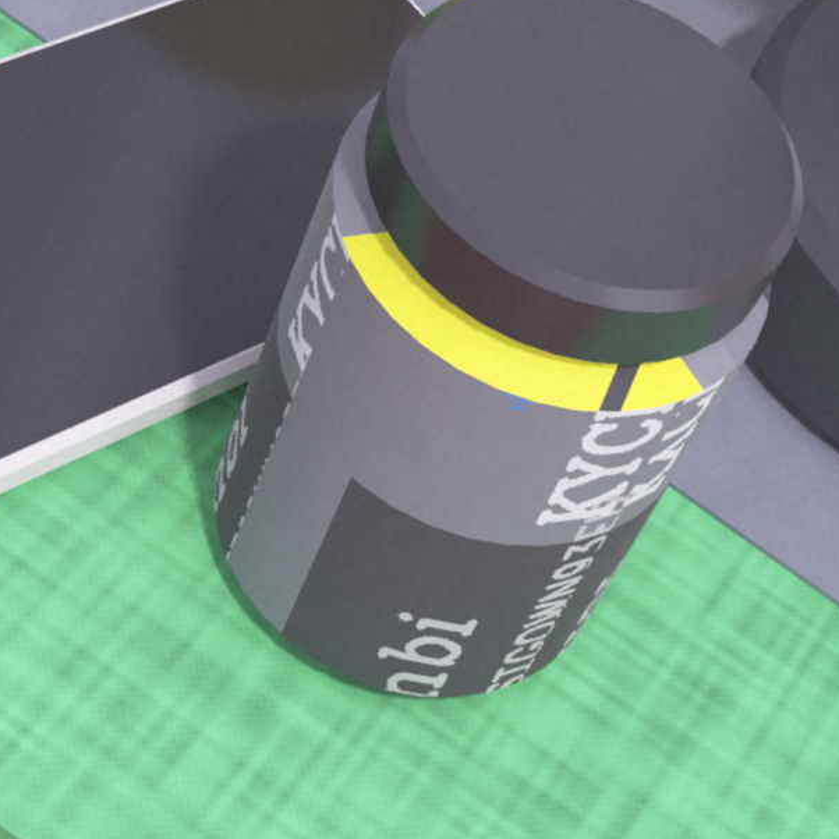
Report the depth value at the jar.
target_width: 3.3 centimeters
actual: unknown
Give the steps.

Physical size ~ 6.1 cm
Edges: (296, 263), (707, 420)
Size in pixels = sqrt((707 - 296)**2 + (420 - 263)**2) = 440 px
Focal length ~ 2710 px
Depth = focal length * physical size / size in pixels = 2710 * 6.1 / 440 = 37.6 cm
